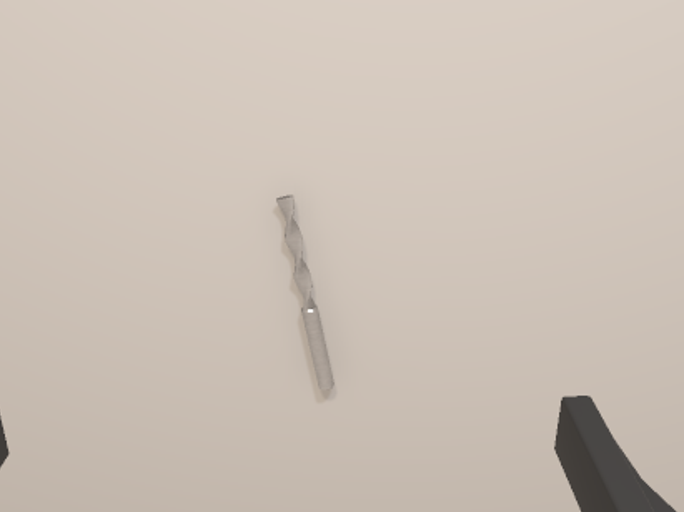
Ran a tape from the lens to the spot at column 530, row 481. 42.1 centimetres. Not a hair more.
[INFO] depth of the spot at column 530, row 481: 42.1 centimetres.
